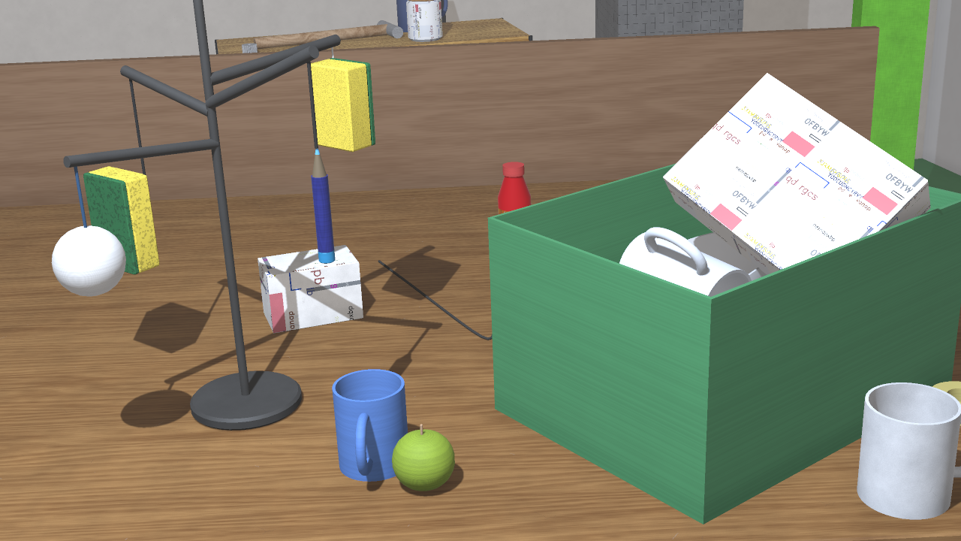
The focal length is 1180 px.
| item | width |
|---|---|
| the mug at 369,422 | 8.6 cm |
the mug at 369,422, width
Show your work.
True span ≈ 8.6 cm (from the question)
Answer: 8.6 cm
